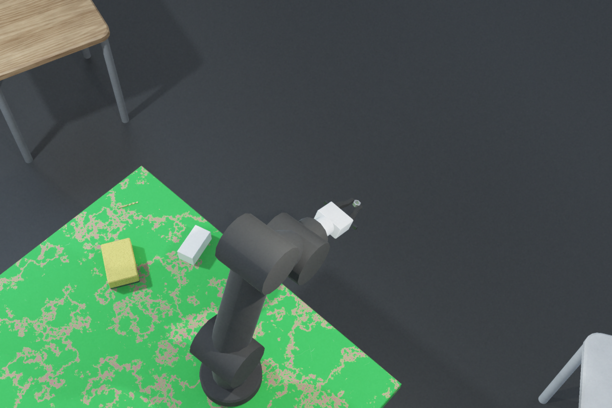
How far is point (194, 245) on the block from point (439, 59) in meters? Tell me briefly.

1.65 meters

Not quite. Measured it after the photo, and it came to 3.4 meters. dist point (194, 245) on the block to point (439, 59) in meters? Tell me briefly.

I get 3.4 meters.

